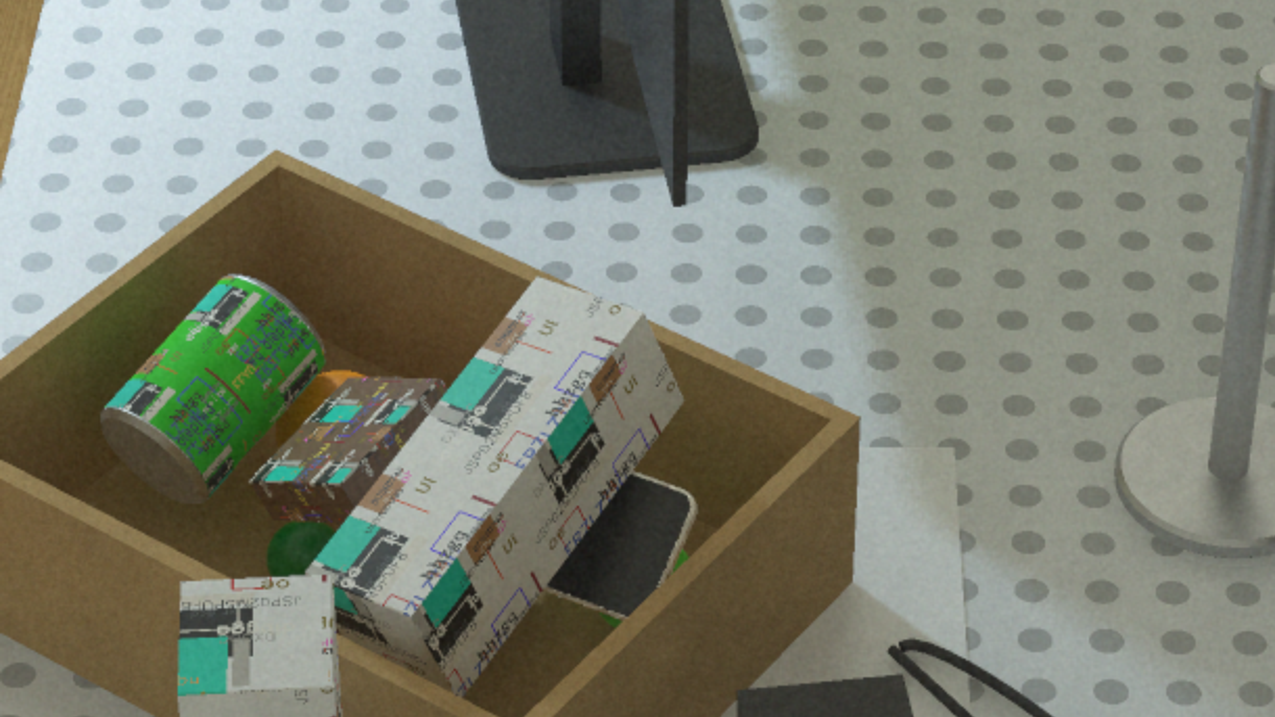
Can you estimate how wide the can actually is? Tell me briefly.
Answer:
About 0.07 m across.
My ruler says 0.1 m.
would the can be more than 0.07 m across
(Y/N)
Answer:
Y
